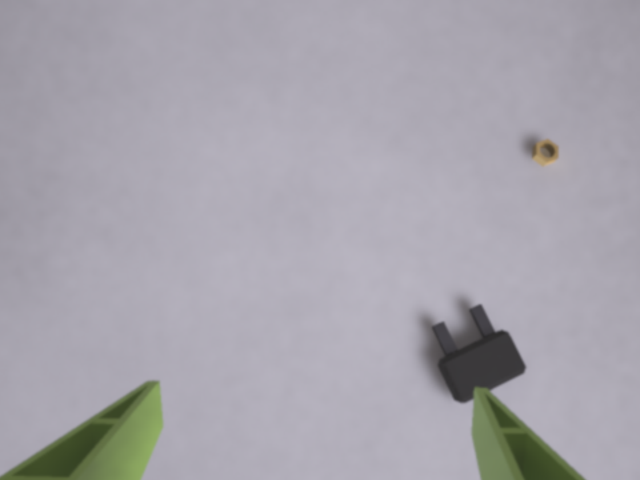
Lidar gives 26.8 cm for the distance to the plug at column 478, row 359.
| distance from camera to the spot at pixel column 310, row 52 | 31.5 cm |
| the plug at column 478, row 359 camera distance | 26.8 cm |
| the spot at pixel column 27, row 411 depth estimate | 26.5 cm |
